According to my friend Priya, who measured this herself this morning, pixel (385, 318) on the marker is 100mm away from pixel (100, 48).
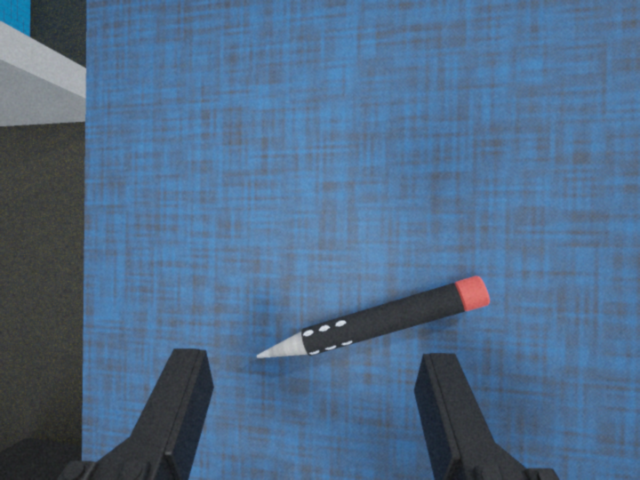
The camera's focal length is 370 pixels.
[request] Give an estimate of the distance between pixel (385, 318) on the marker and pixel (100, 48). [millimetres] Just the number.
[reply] 100
